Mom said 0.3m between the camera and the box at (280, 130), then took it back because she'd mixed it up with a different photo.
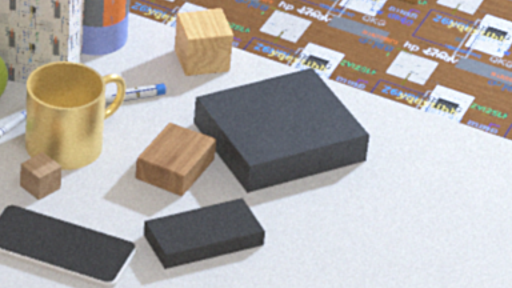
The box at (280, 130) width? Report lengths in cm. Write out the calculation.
Depth ≈ 256.4 cm
Opposite edges: (216, 146), (348, 112)
Apparent size = √((348 − 216)² + (146 − 112)²) = 136 px
Focal length ≈ 2380 px
Physical size = depth × apparent size ÷ focal length = 256.4 × 136 ÷ 2380 = 14.7 cm
